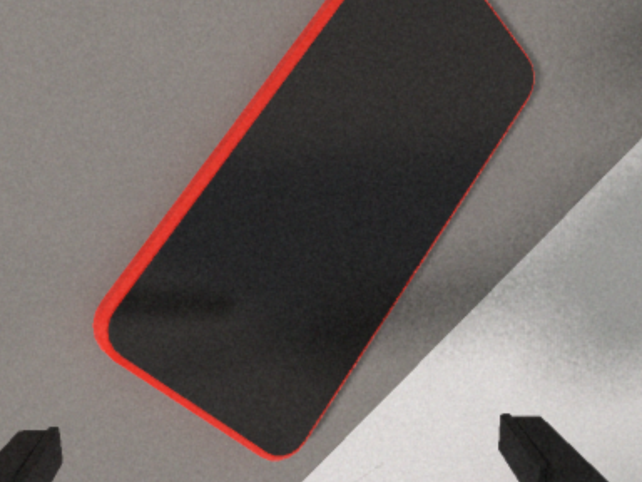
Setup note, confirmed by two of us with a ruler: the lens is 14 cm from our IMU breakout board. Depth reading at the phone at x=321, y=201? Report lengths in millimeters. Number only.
189

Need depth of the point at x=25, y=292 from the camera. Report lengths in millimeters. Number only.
159

